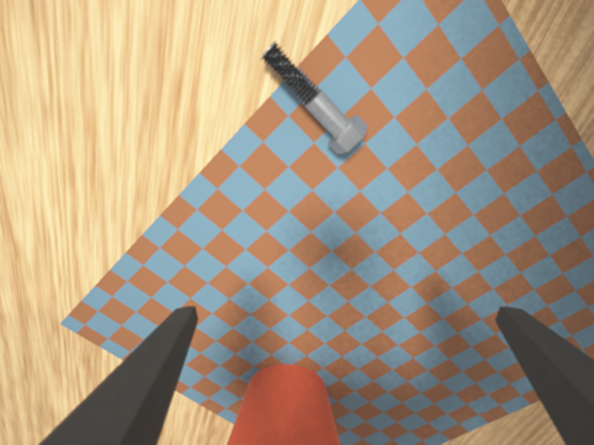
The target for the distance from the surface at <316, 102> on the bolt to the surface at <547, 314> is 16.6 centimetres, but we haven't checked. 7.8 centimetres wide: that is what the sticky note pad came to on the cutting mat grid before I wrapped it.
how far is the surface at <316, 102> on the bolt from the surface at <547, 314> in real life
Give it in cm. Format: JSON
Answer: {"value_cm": 19.4}
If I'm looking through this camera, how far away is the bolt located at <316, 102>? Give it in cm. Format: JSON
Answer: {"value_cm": 13.4}
